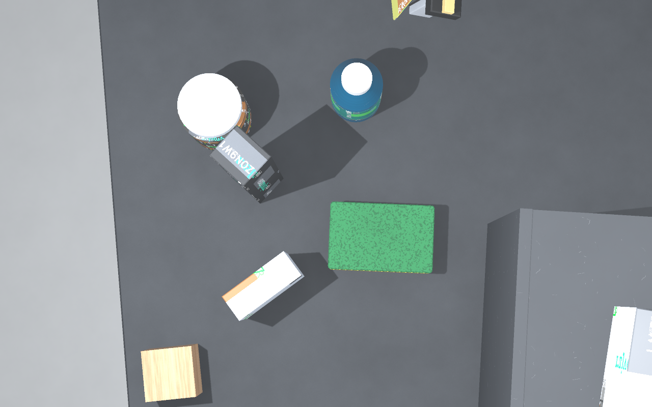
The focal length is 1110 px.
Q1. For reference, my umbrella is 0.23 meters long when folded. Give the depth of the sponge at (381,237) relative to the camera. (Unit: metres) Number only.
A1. 1.143

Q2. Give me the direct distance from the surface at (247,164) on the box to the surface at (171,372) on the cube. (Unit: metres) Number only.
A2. 0.257

